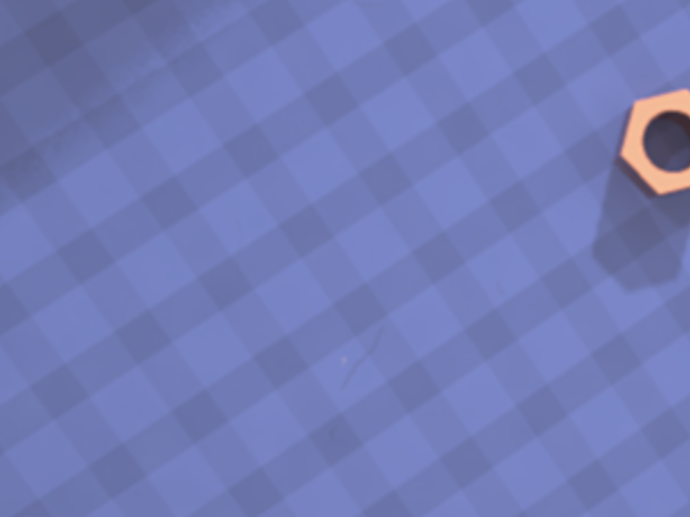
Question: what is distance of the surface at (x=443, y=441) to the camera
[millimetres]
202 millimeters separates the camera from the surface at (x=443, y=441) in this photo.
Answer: 202

